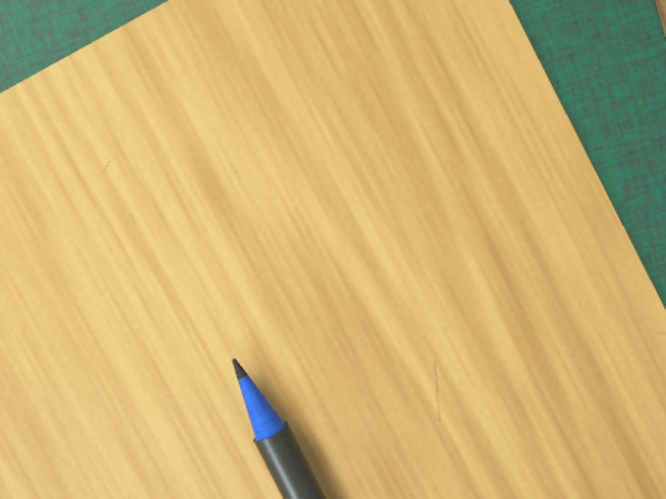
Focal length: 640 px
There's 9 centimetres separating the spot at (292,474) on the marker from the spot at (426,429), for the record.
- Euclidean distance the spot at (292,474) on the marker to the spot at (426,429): 9 centimetres.
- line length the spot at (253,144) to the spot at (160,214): 7 centimetres.
